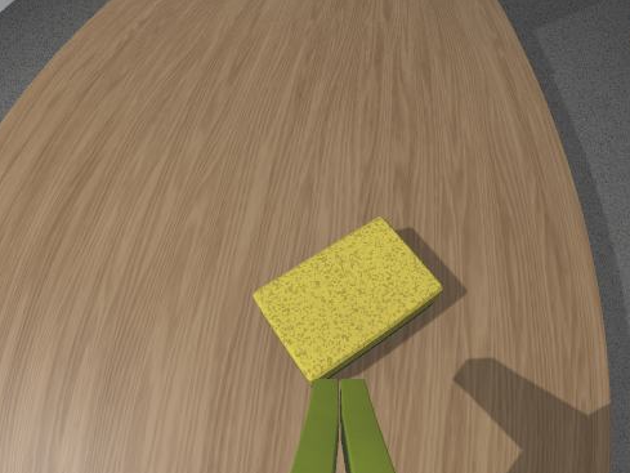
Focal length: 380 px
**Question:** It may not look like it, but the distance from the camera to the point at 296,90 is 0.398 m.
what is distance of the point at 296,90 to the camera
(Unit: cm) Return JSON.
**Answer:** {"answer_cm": 39.8}

